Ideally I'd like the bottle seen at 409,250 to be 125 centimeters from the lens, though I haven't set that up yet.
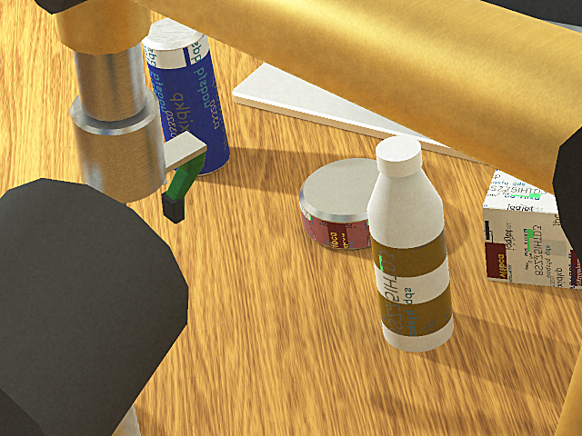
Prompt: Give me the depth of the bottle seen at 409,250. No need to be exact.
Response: about 95 centimeters

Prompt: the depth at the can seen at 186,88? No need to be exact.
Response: about 116 centimeters

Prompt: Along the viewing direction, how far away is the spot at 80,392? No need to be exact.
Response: about 46 centimeters

